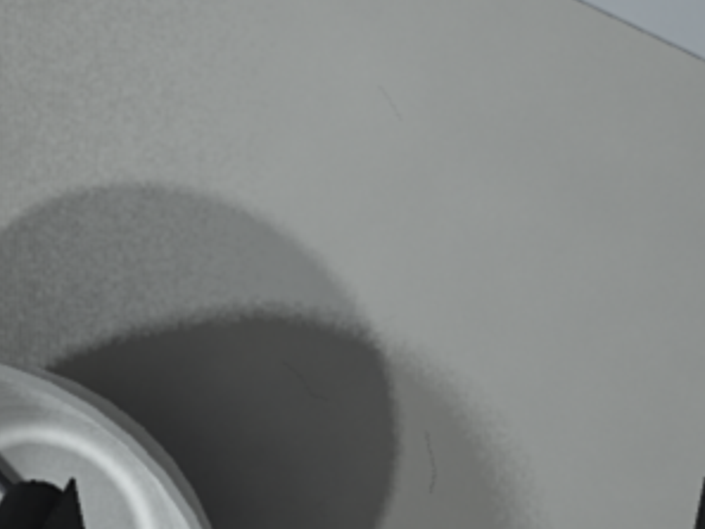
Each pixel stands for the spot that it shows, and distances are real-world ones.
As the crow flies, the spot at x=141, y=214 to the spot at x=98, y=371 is 2 in.
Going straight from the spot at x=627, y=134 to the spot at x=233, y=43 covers 4.1 in.
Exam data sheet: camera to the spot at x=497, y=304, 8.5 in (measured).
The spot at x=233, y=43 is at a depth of 8.3 in.
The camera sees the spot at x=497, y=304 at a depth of 8.5 in.
